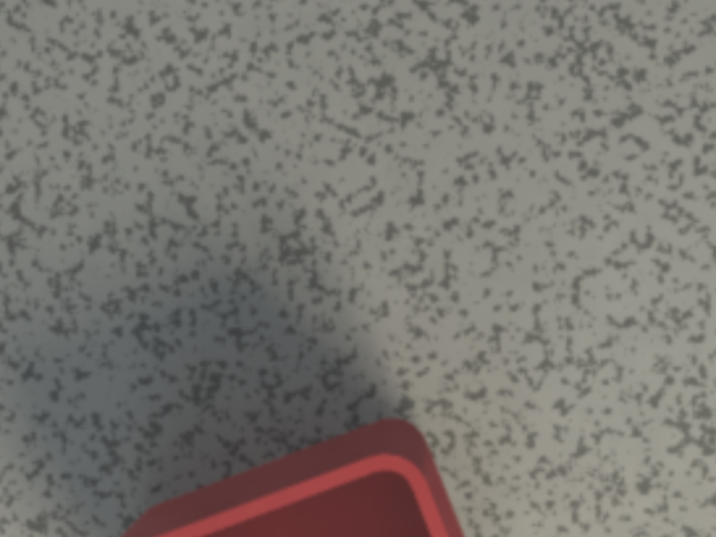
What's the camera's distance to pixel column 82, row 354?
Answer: About 37.9 centimetres.
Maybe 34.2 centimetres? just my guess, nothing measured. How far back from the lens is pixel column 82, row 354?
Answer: About 37.9 centimetres.
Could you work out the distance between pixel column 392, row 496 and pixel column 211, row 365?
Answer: About 6.9 centimetres.
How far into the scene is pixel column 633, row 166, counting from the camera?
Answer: About 36.7 centimetres.
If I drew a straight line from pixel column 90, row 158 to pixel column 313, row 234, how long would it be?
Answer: About 7.5 centimetres.
